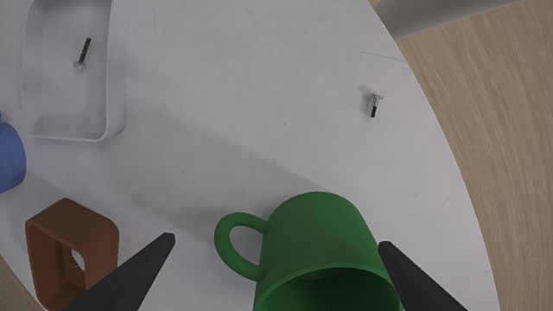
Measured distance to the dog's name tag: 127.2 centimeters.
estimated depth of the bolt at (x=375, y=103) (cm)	20.3
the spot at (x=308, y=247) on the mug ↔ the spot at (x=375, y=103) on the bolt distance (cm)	11.7
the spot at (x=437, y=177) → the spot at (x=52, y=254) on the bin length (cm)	39.2
